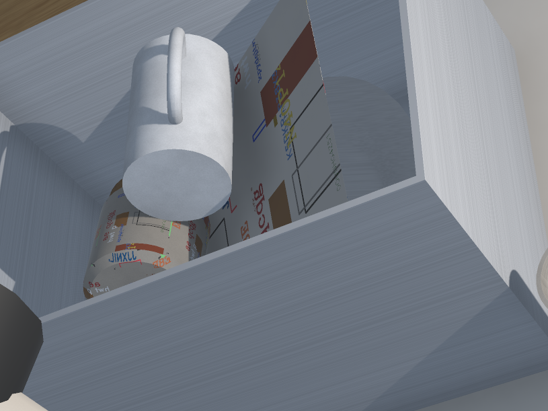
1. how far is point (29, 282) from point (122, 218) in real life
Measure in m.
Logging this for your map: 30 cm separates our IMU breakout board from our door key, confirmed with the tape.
0.155 meters
